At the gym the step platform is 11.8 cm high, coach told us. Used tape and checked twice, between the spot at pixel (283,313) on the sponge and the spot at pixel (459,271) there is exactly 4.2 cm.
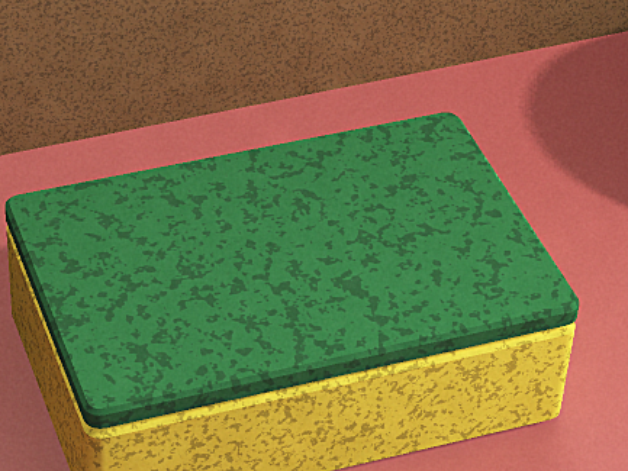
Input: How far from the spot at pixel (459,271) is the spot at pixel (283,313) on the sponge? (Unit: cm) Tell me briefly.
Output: Straight line: 4.2 cm.
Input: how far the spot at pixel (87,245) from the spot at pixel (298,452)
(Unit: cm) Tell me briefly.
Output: 6.6 cm
